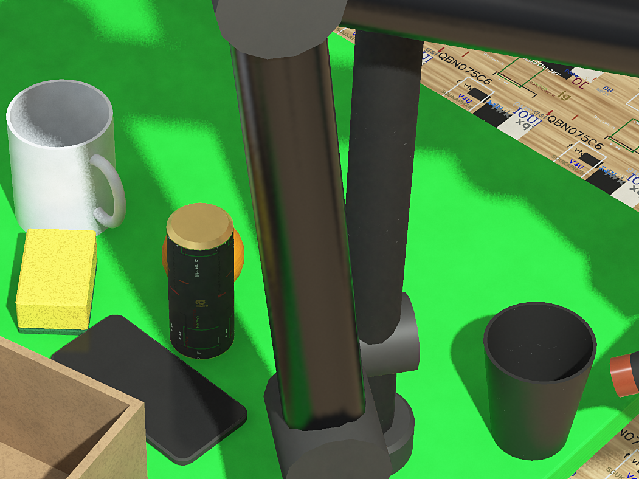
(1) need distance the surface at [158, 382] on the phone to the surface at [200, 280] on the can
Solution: Approximately 0.3 ft
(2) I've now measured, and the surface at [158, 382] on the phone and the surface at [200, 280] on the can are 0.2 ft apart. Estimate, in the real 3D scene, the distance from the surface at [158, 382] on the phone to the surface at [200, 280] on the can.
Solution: 0.2 ft
